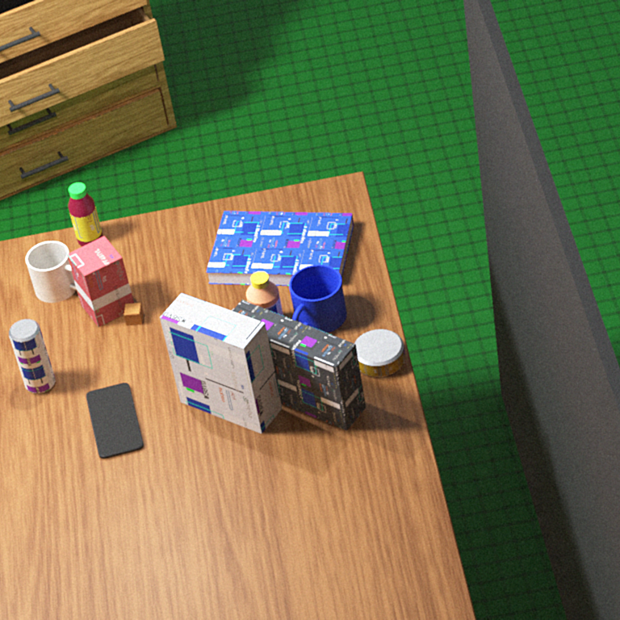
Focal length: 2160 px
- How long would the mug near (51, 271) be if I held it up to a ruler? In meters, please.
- approx. 0.11 m
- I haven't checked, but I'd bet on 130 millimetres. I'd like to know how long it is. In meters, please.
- approx. 0.11 m
